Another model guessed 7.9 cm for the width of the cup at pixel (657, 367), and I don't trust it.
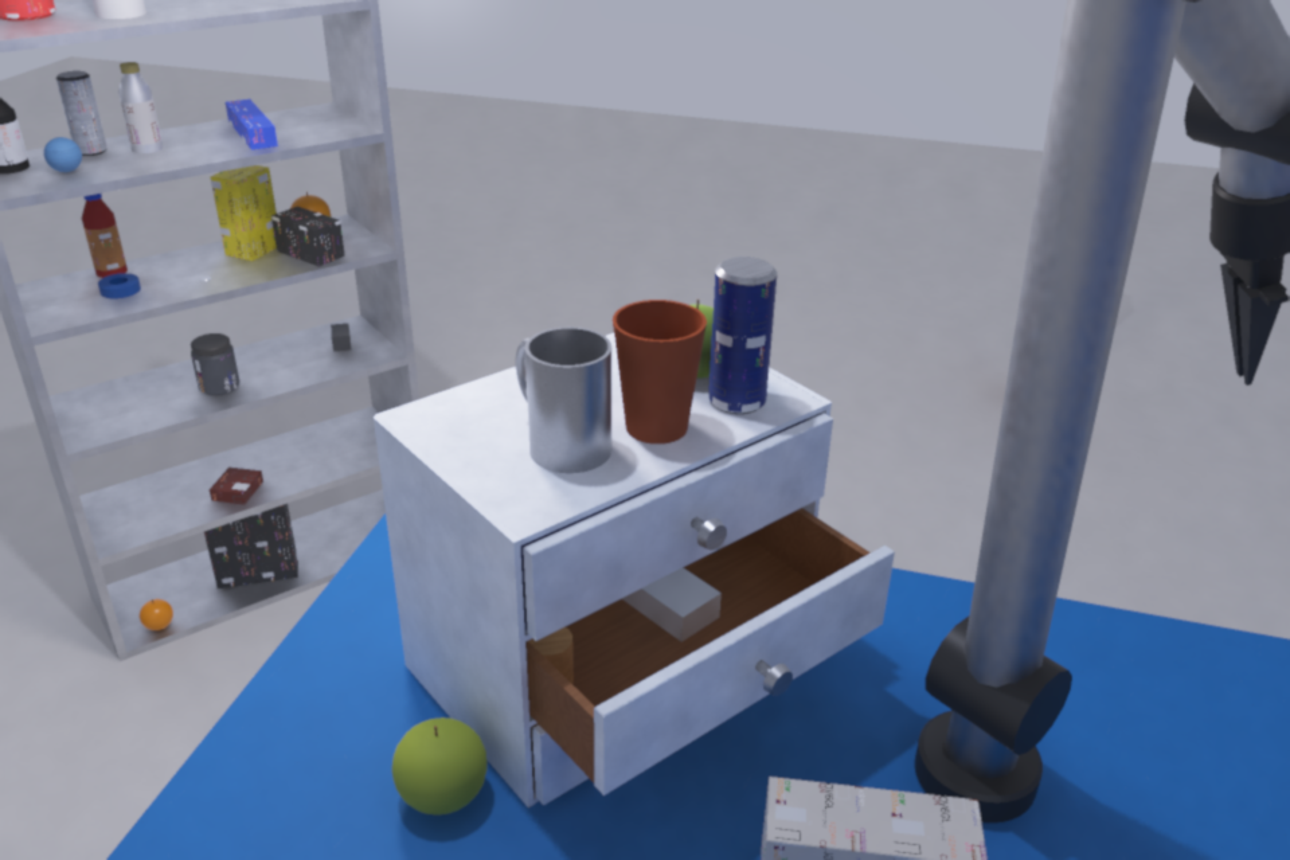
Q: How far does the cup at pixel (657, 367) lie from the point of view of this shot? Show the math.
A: Actual span ~ 6.5 cm
Edge pixels: (618, 372), (696, 372)
Span in the image = 696 - 618 = 78 px
Focal length ~ 1130 px
Depth = focal length * actual span / span in the image = 1130 * 6.5 / 78 = 94.2 cm
